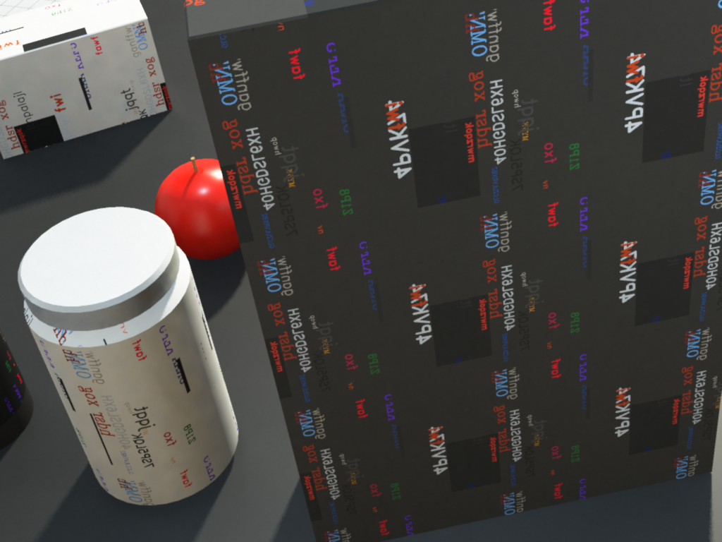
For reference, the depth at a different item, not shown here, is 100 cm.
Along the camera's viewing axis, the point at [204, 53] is 36.5 cm out.
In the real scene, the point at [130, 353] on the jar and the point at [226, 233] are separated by 19.5 cm, point to point.
